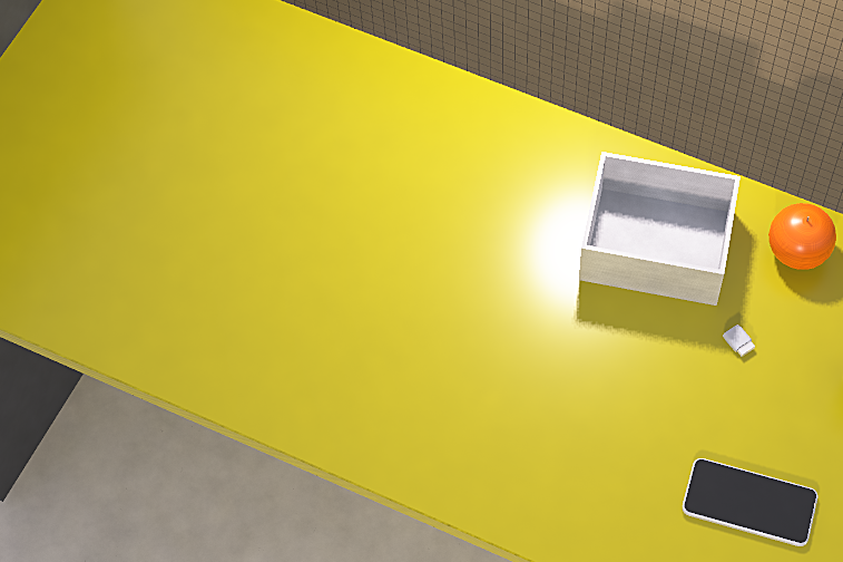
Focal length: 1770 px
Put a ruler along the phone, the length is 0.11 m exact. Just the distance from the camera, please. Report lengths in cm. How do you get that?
Actual span ≈ 11.0 cm (from the question)
Edges: (688, 485), (811, 519)
Span in pixels = sqrt((811 - 688)^2 + (519 - 485)^2) = 128 px
Distance from the camera = focal length * actual span / span in pixels = 1770 * 11.0 / 128 = 152.1 cm
